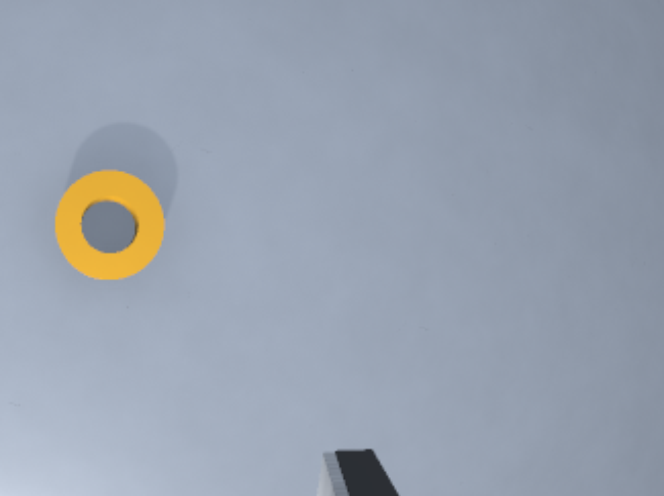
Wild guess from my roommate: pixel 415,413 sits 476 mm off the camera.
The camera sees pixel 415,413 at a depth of 398 mm.
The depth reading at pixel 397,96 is 408 mm.
